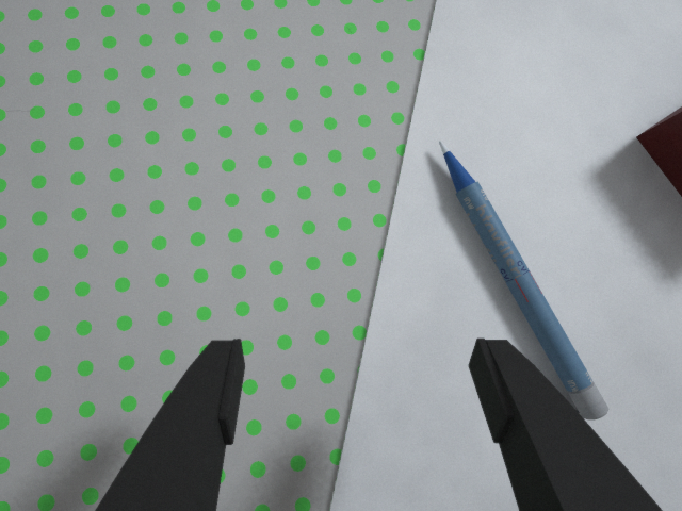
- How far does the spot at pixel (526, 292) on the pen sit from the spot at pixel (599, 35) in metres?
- 0.14 m
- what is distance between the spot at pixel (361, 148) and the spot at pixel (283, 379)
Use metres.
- 0.11 m
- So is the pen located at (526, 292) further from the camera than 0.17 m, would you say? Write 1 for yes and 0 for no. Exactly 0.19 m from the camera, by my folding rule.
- 1
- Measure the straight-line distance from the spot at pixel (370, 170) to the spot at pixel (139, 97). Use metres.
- 0.11 m
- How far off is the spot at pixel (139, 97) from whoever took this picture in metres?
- 0.2 m
